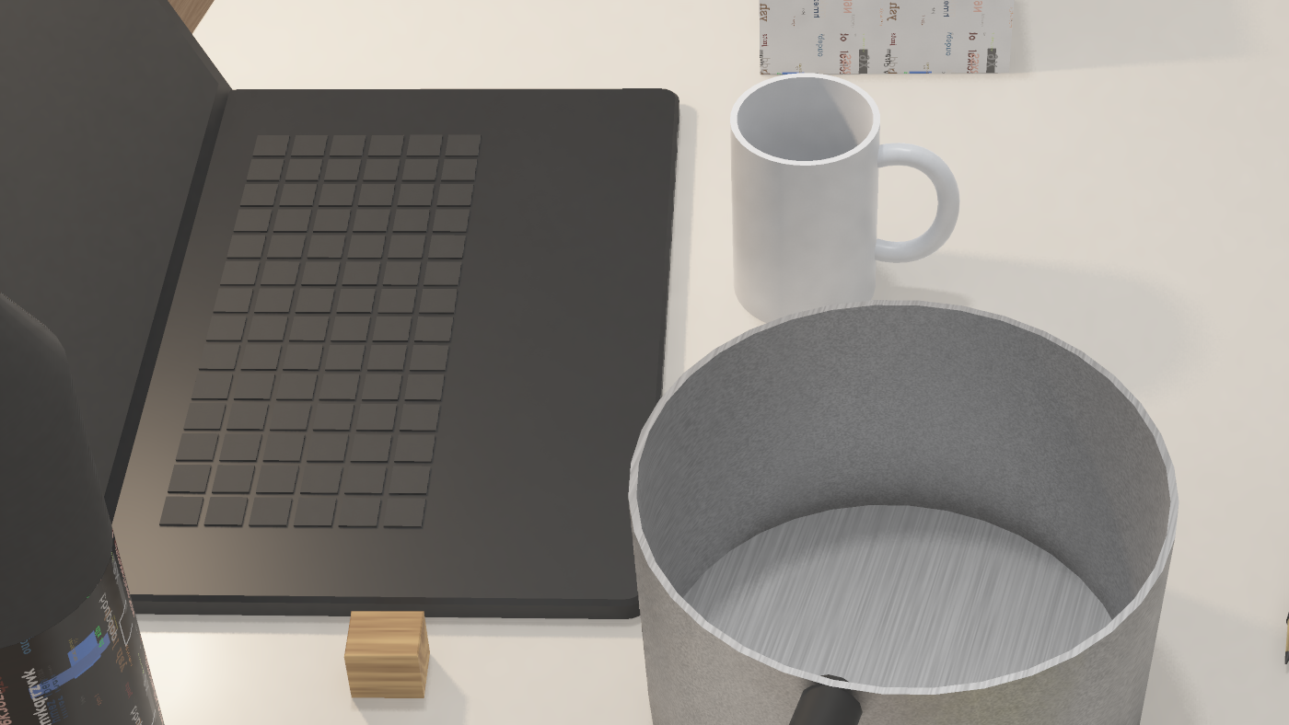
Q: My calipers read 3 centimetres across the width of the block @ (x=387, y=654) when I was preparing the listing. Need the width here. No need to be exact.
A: The block @ (x=387, y=654) measures 3 centimetres across.
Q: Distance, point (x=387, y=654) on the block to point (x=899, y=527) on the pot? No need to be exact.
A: The direct distance between point (x=387, y=654) on the block and point (x=899, y=527) on the pot works out to 20 centimetres.
